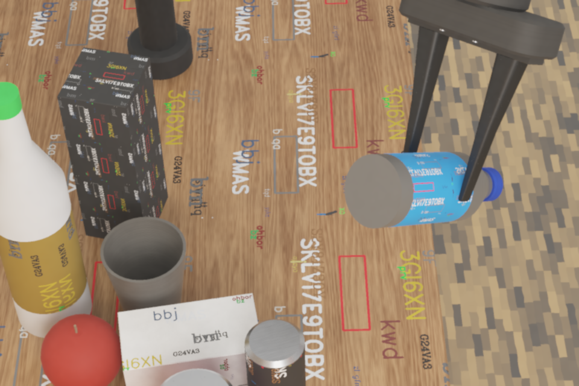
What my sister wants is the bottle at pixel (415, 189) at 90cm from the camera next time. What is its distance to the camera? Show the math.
Physical size ~ 5.7 cm
Opposite edges: (422, 152), (425, 223)
Apparent size = sqrt((425 - 422)**2 + (223 - 152)**2) = 71 px
Focal length ~ 1300 px
Depth = focal length * physical size / apparent size = 1300 * 5.7 / 71 = 104.4 cm
